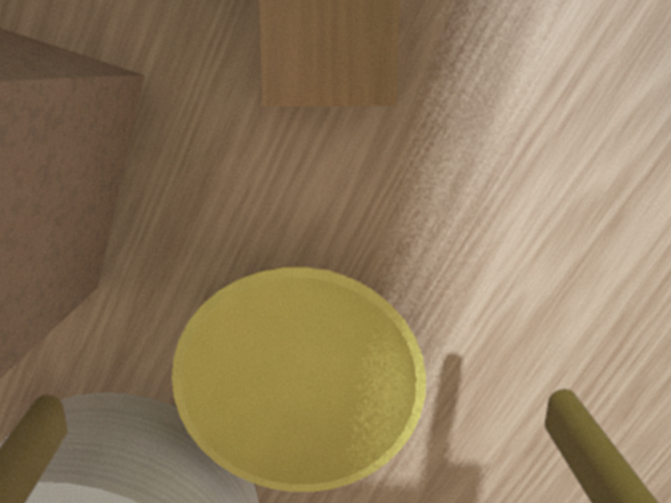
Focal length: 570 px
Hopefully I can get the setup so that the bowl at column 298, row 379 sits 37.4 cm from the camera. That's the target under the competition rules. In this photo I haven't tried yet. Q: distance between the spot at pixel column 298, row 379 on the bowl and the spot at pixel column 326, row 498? 5.6 cm.
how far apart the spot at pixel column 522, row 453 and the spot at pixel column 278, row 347 10.1 cm.
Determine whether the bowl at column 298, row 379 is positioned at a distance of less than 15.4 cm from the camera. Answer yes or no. No.
